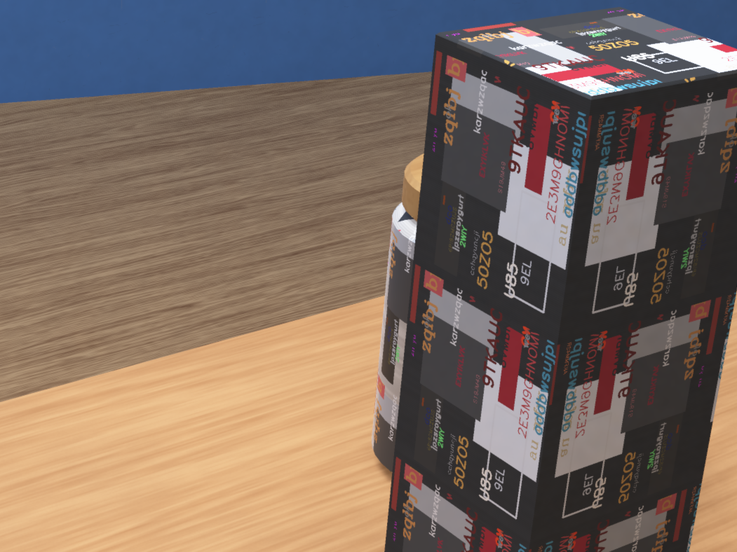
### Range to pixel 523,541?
20.9 inches

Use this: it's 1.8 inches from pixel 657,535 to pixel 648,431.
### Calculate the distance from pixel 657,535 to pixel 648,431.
1.8 inches

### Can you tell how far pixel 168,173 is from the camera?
111.2 inches

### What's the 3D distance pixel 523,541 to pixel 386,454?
6 inches

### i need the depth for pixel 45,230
101.1 inches

